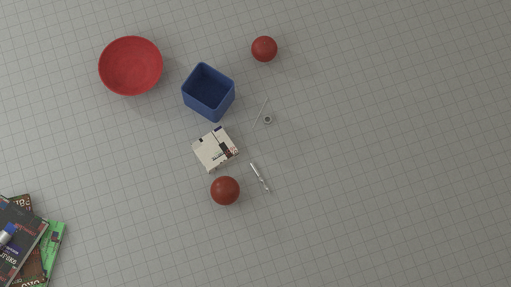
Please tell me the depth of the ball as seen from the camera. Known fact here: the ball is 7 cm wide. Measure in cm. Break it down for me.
Actual size = 7.0 cm (as stated)
Opposite edges: (214, 180), (235, 200)
Size in the image = sqrt((235 - 214)^2 + (200 - 180)^2) = 29 px
Focal length ≈ 790 px
Distance = focal length * actual size / size in the image = 790 * 7.0 / 29 = 190.7 cm
